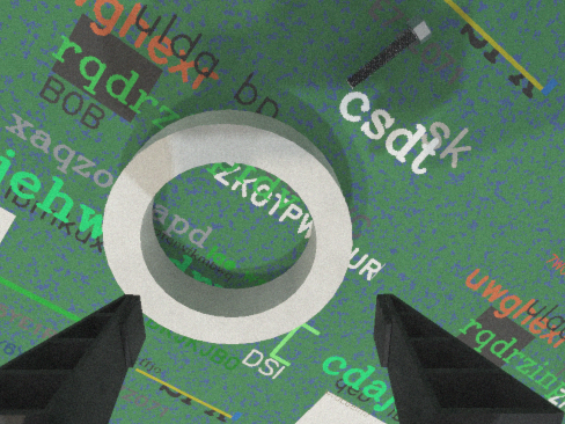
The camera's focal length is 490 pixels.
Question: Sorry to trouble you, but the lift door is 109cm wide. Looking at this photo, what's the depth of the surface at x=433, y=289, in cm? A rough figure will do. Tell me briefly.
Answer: It's about 25cm away.

